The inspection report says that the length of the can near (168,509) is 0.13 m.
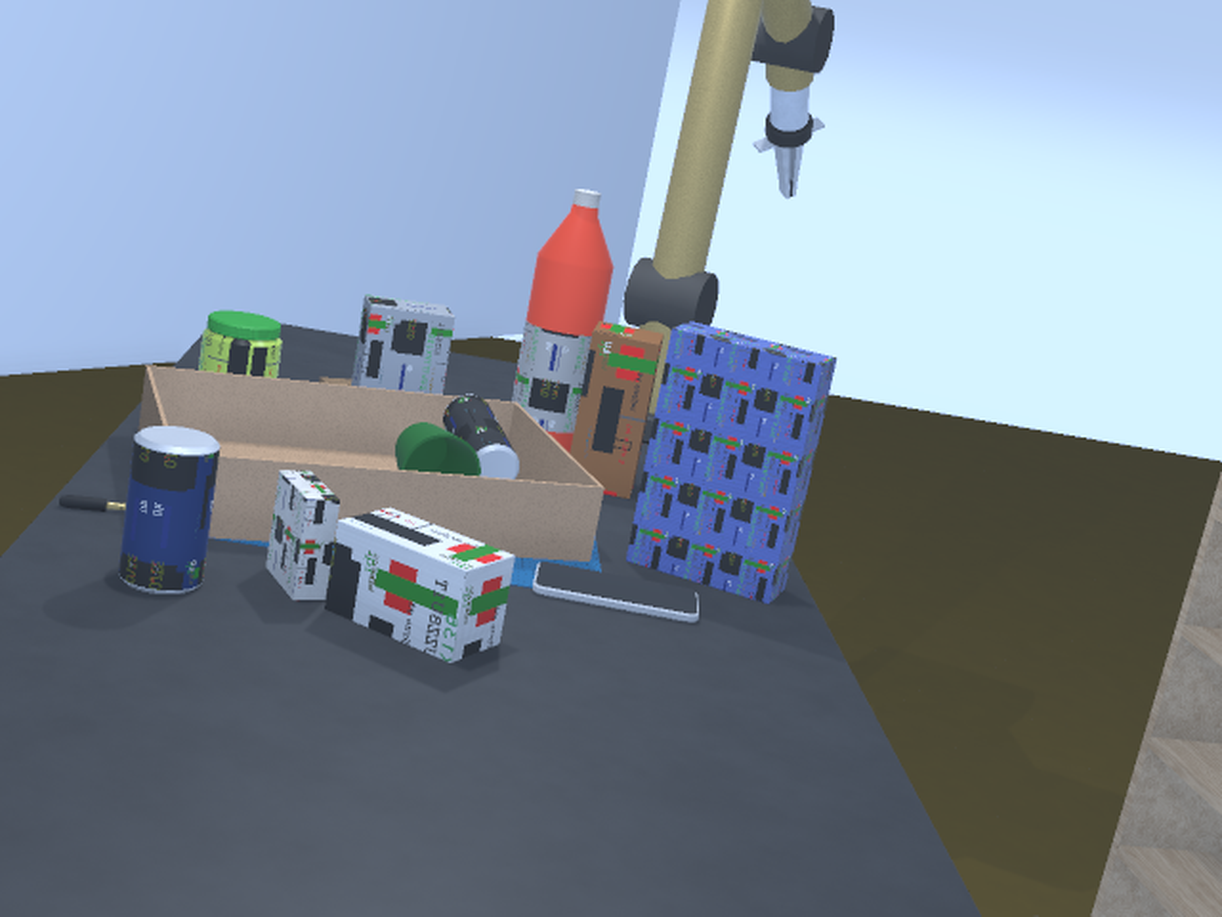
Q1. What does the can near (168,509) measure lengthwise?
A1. 0.13 m

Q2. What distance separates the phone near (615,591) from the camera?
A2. 1.44 m

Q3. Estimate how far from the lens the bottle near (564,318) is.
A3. 1.79 m

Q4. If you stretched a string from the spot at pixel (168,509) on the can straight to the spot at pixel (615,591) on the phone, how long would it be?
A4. 0.4 m

